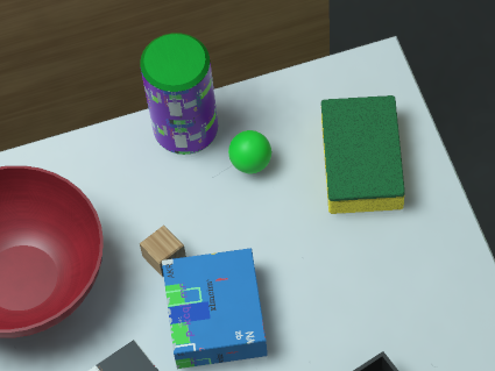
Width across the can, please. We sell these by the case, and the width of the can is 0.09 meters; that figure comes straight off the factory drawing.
0.09 meters
